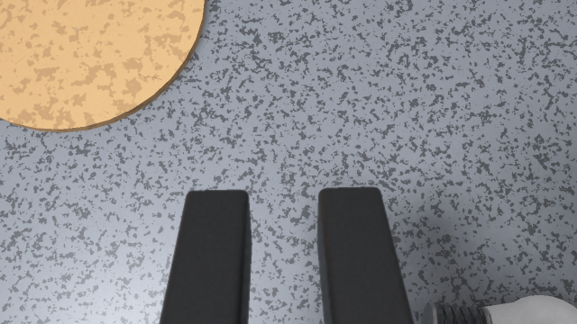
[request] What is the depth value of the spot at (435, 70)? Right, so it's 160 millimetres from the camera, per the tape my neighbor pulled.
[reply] That's 160 millimetres.
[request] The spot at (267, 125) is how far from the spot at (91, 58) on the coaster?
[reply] I get 56 millimetres.
